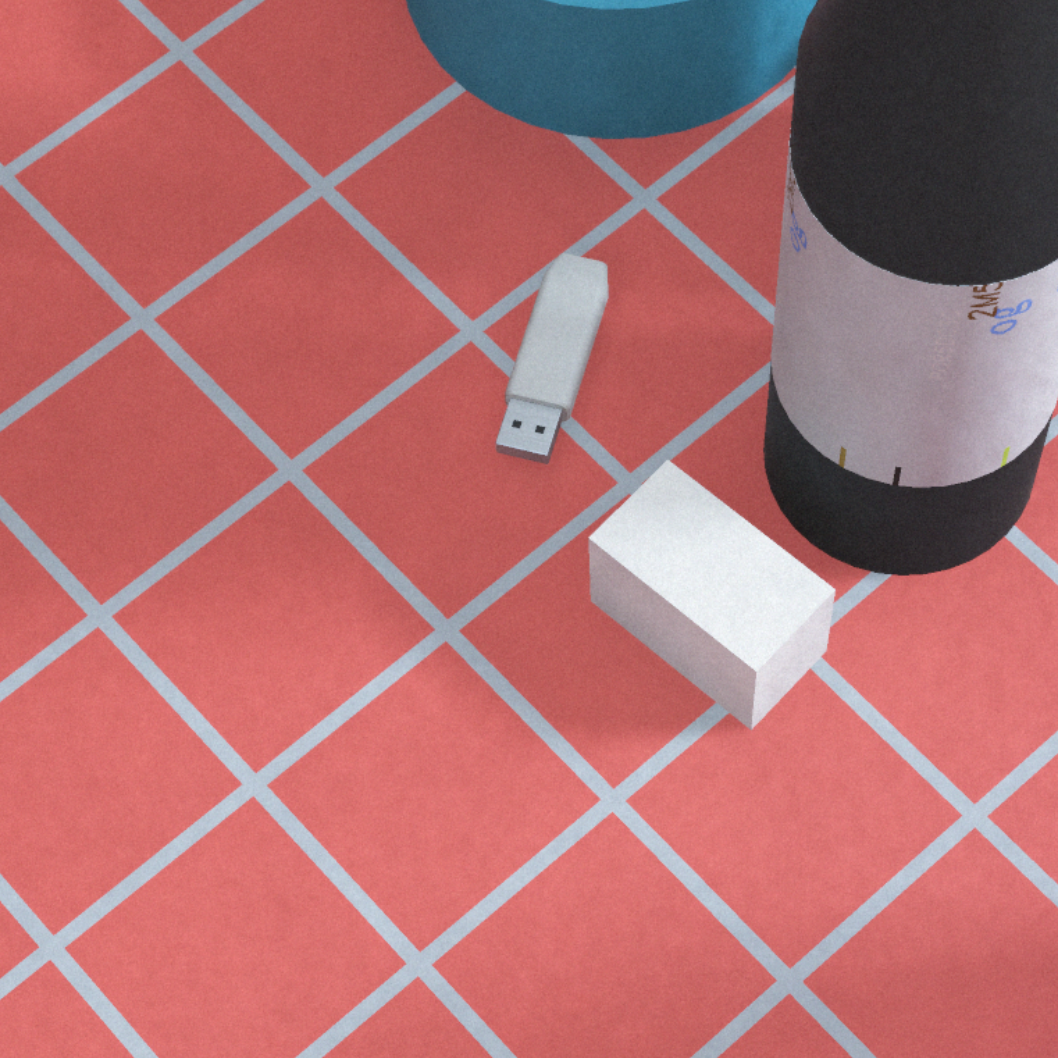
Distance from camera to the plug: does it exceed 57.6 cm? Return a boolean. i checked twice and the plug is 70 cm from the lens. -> True
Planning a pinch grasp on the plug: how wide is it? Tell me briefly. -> 1.7 cm
